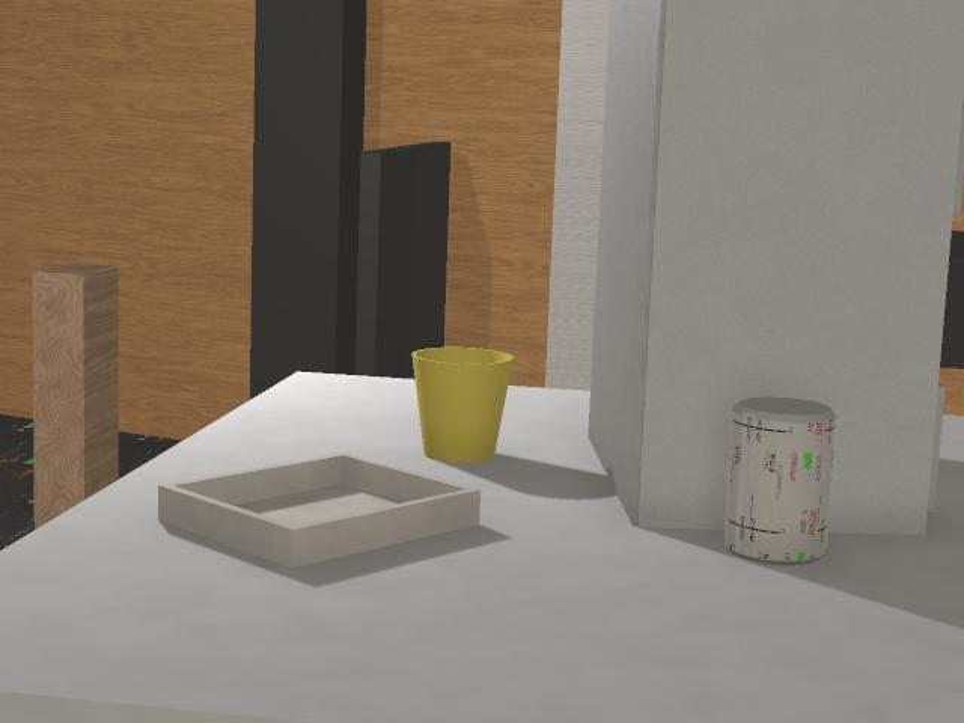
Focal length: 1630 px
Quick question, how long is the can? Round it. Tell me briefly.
Roughly 5 in.
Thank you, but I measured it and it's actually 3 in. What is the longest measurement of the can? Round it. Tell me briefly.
3 in end to end.
